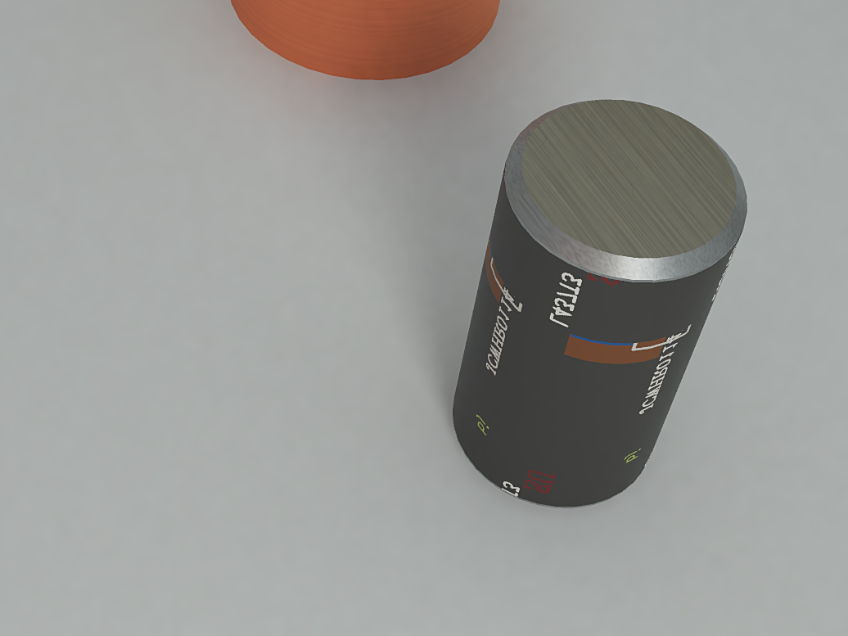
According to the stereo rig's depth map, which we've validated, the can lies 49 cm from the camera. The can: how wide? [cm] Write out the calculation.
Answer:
Distance from the camera = 49.0 cm (as stated)
Edge pixels: (484, 260), (694, 346)
Span in pixels = √((694 - 484)² + (346 - 260)²) = 227 px
Focal length ≈ 1590 px
Physical span = distance from the camera · span in pixels / focal length = 49.0 · 227 / 1590 = 7.0 cm
